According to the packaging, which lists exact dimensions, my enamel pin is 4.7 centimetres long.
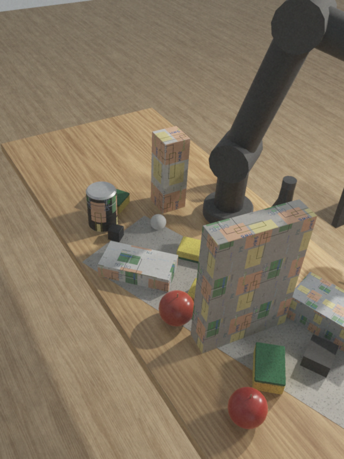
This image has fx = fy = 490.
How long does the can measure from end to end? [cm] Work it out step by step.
Distance from the camera ≈ 121.0 cm
Edges: (100, 181), (103, 232)
Size in pixels = √((103 - 100)² + (232 - 181)²) = 51 px
True size = distance from the camera · size in pixels / focal length = 121.0 · 51 / 490 = 12.6 cm
